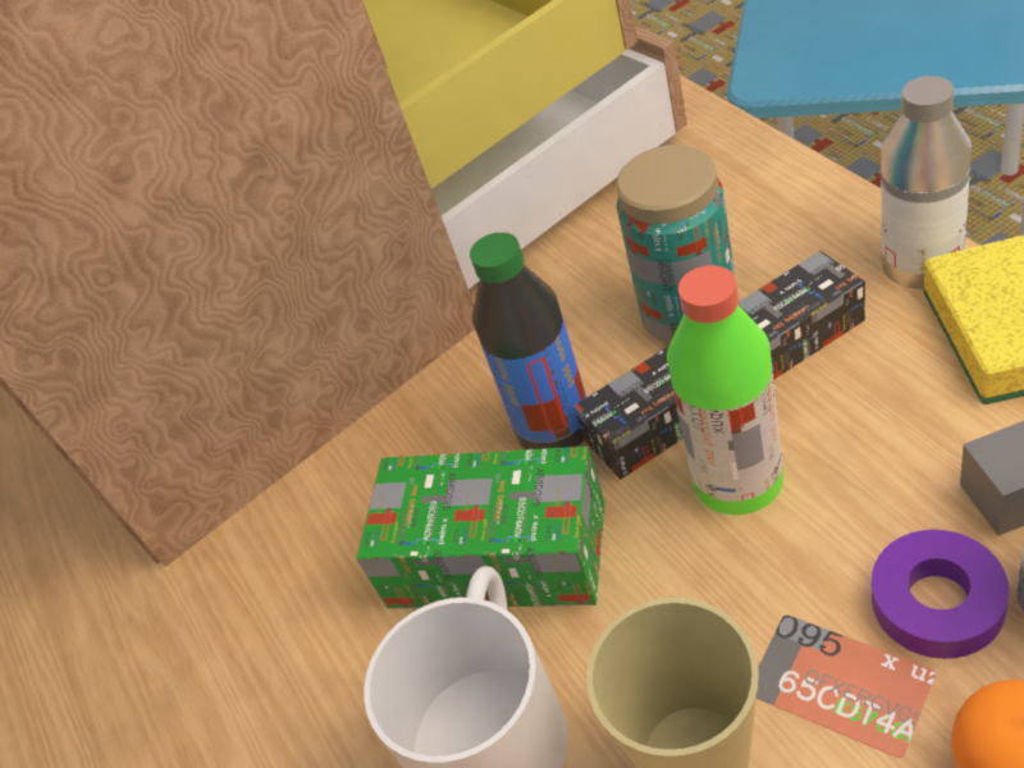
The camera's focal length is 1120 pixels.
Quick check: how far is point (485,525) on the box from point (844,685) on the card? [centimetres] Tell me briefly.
Just about 21.7 centimetres.
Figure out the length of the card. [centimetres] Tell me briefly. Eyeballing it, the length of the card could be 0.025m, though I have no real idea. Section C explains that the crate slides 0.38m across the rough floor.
It's about 8.5 centimetres long.
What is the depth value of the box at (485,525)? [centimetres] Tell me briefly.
Close to 65.9 centimetres.
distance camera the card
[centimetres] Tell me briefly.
It's 60.5 centimetres away.
